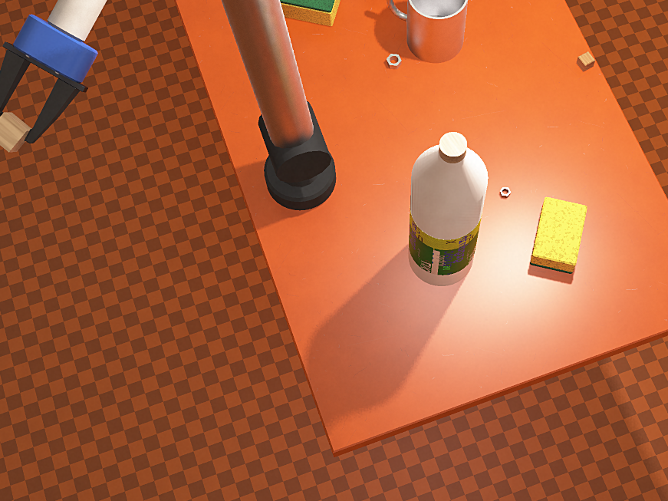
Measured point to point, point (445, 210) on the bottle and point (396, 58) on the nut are 424 mm apart.
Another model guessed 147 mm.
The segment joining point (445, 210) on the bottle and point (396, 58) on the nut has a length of 424 mm.
